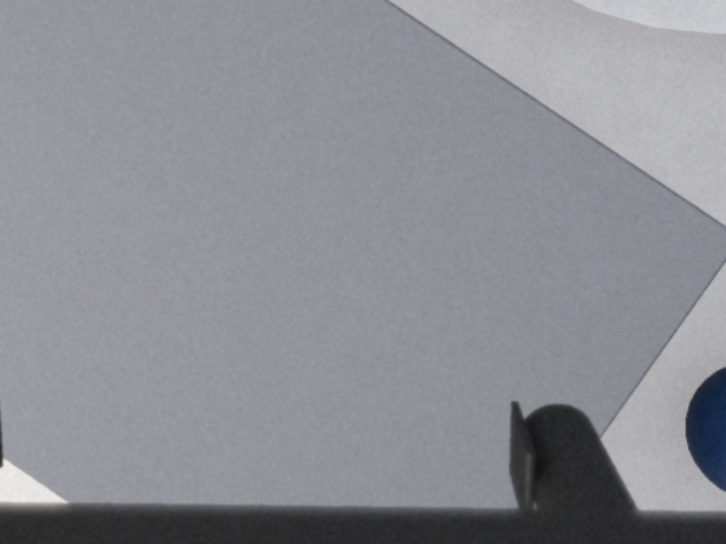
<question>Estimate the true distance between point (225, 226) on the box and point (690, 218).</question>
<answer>around 11.4 centimeters</answer>
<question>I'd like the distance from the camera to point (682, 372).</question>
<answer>around 30.7 centimeters</answer>
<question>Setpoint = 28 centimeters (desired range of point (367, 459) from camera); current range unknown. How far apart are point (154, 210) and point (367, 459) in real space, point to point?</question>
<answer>around 8.2 centimeters</answer>
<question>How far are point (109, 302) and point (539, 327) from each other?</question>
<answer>around 10.8 centimeters</answer>
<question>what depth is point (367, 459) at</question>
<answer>around 25.5 centimeters</answer>
